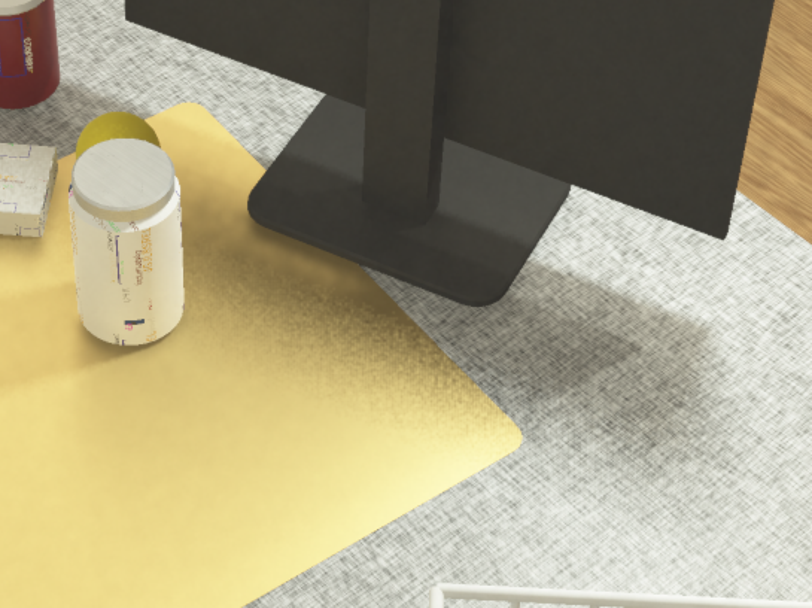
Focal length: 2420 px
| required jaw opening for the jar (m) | 0.08 |
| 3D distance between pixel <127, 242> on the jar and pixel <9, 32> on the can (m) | 0.28 |
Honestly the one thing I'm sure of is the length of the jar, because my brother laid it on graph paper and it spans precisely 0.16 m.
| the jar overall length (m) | 0.16 |
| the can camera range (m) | 1.93 |
